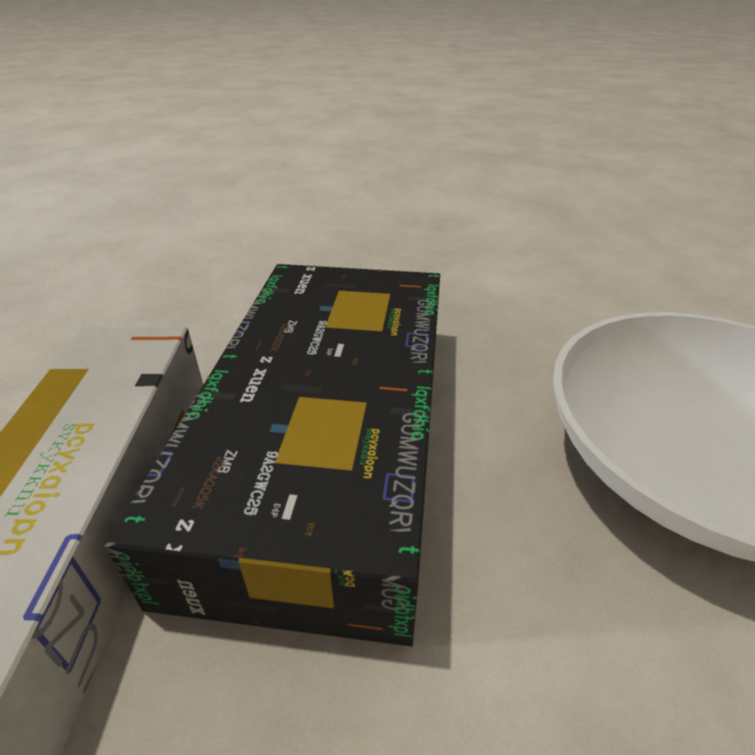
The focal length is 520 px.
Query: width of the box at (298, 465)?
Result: 86 mm.
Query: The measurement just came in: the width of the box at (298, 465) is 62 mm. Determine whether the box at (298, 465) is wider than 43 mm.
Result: Yep.
